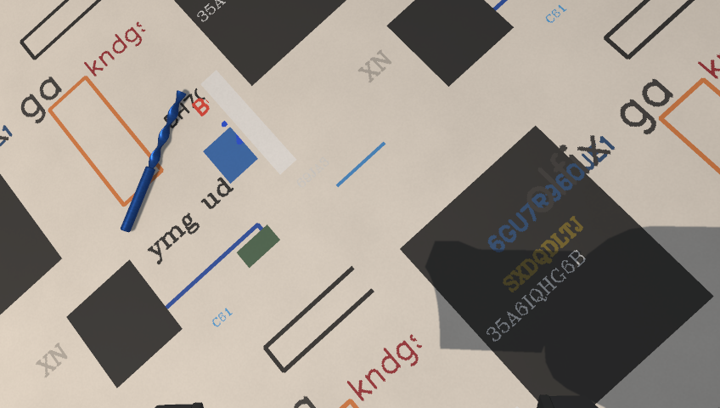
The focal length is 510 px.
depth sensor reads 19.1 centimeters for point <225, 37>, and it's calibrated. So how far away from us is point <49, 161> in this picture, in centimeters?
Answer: 19.3 cm.
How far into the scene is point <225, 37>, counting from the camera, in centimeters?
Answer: 19.1 cm.
